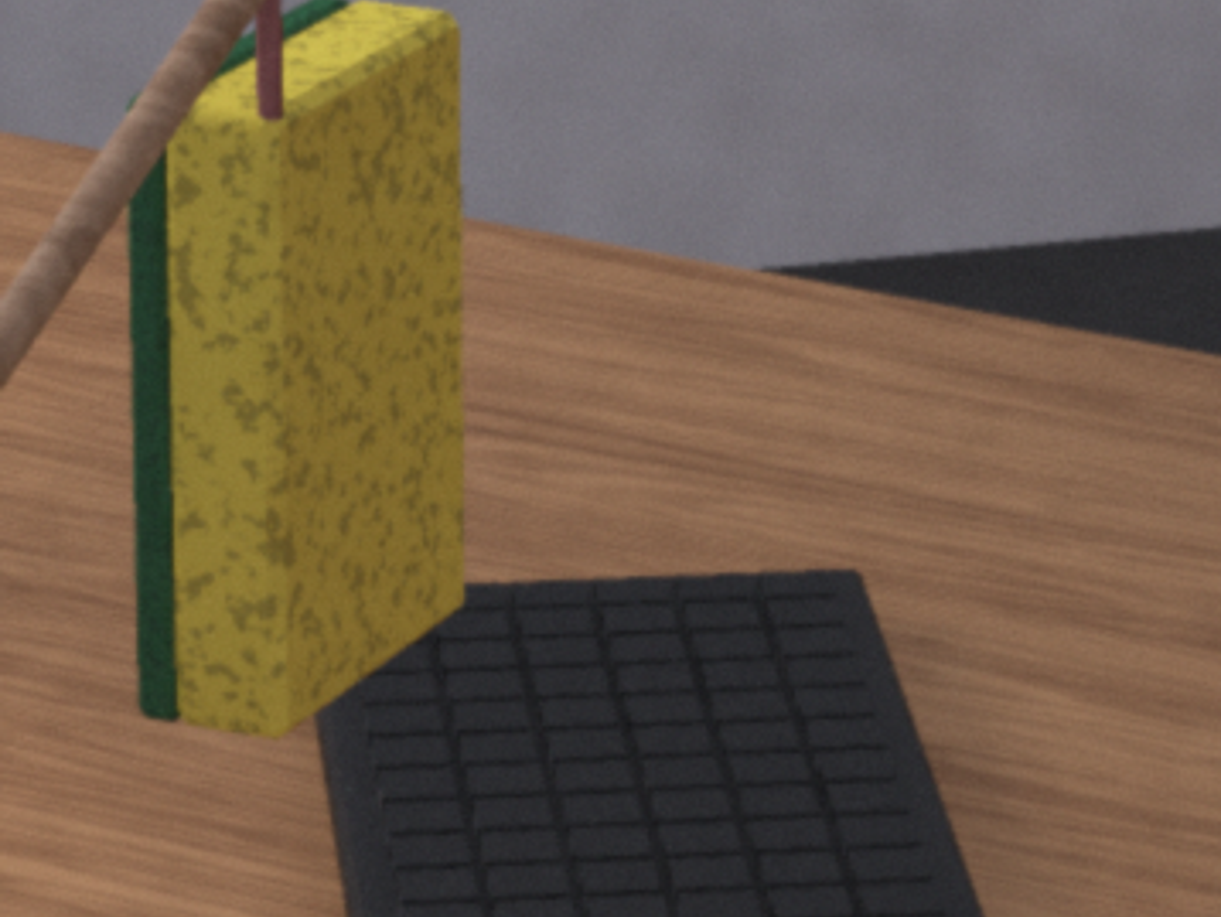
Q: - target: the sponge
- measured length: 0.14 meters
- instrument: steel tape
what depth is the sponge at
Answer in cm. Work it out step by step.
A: True span ≈ 14.0 cm (from the question)
Edge pixels: (291, 12), (300, 721)
Span in pixels = √((300 - 291)² + (721 - 12)²) = 709 px
Focal length ≈ 7780 px
Distance from the camera = focal length × true span / span in pixels = 7780 × 14.0 / 709 = 153.6 cm
